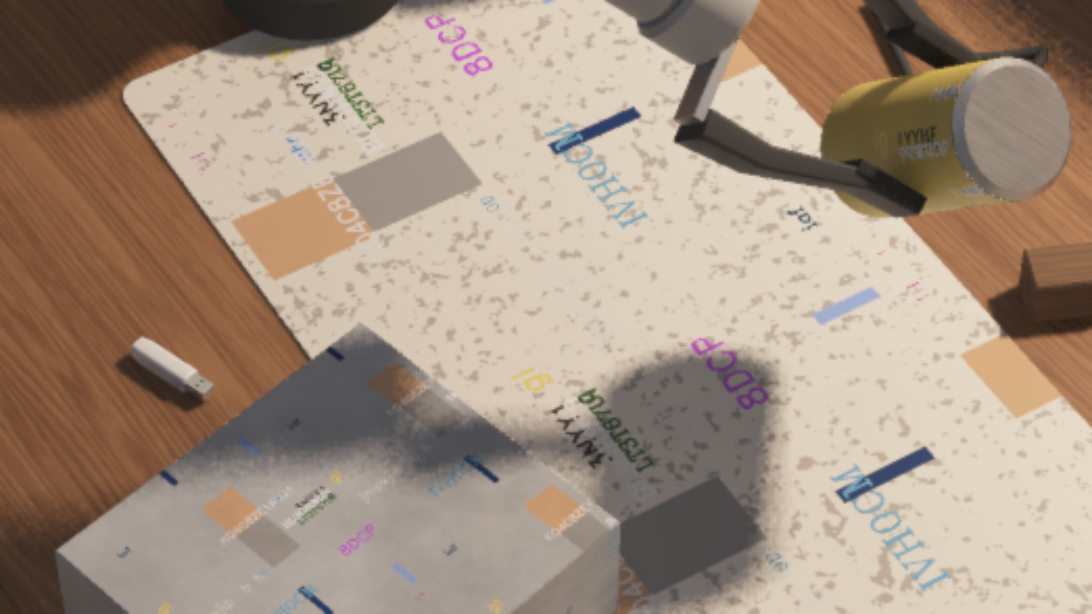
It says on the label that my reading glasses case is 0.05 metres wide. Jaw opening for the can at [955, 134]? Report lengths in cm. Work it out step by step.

Depth ≈ 168.7 cm
Opposite edges: (937, 70), (954, 207)
Span in pixels = √((954 − 937)² + (207 − 70)²) = 138 px
Focal length ≈ 3660 px
Real span = depth × span in pixels / focal length = 168.7 × 138 / 3660 = 6.4 cm
